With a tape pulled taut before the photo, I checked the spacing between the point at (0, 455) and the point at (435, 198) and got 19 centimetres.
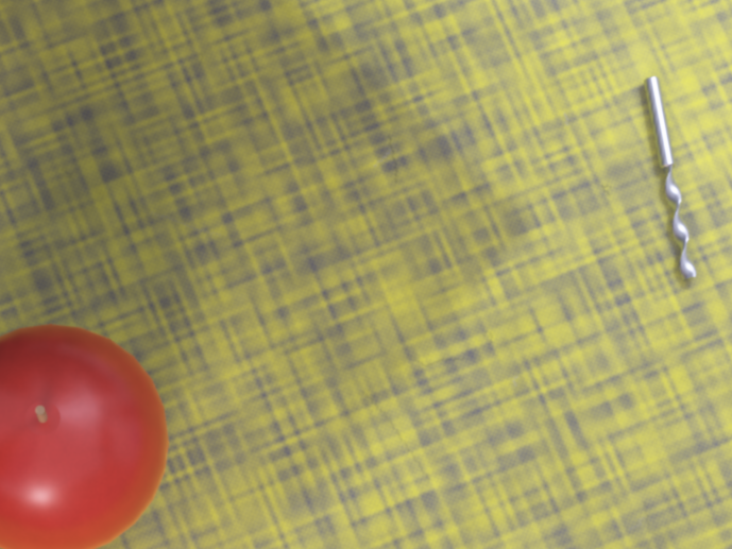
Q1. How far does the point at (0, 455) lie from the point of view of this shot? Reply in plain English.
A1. Measured from the camera, the point at (0, 455) is 90 centimetres away.

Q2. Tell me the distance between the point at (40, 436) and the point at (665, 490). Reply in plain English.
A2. The vector from the point at (40, 436) to the point at (665, 490) has a length of 22 centimetres.

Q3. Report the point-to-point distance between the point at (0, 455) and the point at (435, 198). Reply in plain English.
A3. Measured in 3D, the distance from the point at (0, 455) to the point at (435, 198) is 19 centimetres.

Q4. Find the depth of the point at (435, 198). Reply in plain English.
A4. Measured from the camera, the point at (435, 198) is 99 centimetres away.

